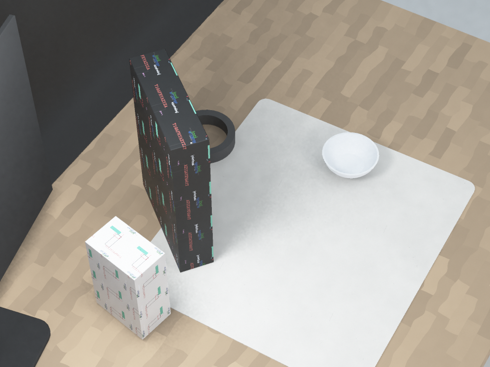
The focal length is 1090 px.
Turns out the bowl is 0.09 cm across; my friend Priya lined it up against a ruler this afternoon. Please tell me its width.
It looks closer to 0.09 meters, so I'd double-check that 0.09 cm.

